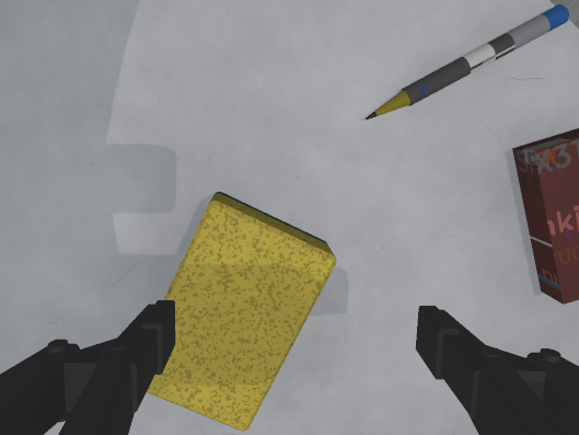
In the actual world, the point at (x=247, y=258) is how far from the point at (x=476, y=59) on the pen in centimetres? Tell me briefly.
About 14.5 cm, straight-line.
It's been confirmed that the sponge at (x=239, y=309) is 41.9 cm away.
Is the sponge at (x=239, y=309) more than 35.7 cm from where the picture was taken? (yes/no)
Yes
